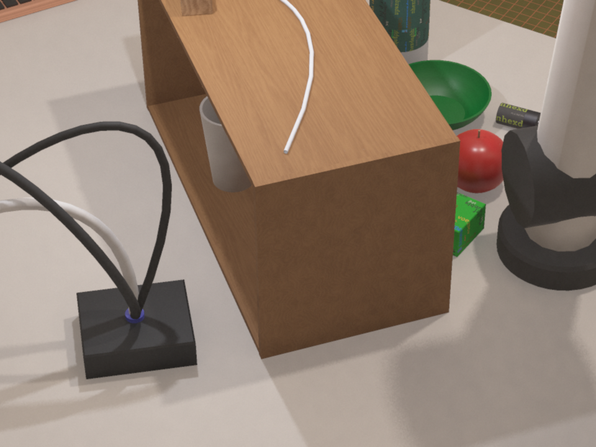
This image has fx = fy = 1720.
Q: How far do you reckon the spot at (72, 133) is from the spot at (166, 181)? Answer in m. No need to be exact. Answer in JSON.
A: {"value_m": 0.1}
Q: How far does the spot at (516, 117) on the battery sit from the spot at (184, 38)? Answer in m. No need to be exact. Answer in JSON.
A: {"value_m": 0.5}
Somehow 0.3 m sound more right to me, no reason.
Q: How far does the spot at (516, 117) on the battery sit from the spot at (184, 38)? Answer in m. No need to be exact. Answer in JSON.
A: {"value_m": 0.5}
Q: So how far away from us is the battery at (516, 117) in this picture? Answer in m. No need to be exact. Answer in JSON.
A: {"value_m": 2.1}
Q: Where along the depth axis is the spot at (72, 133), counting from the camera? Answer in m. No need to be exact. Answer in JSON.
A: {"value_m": 1.7}
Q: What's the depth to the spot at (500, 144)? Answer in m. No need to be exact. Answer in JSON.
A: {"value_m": 2}
